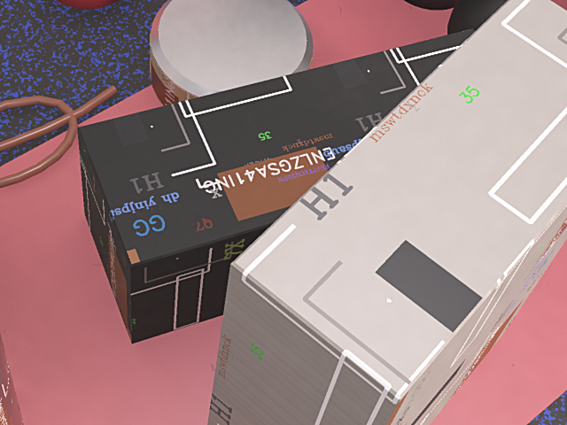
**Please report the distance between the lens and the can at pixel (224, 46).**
About 53.9 centimetres.

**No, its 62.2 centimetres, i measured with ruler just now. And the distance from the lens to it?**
62.2 centimetres.

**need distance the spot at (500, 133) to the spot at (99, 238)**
About 25.9 centimetres.

